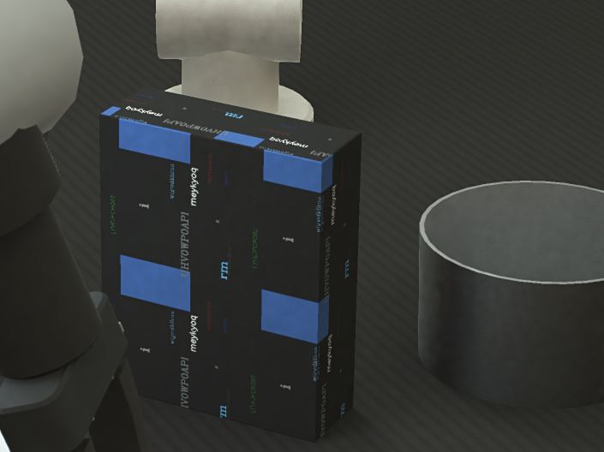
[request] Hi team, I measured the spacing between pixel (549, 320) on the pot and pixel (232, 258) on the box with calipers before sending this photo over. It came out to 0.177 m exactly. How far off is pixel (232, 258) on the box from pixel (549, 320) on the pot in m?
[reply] 0.177 m
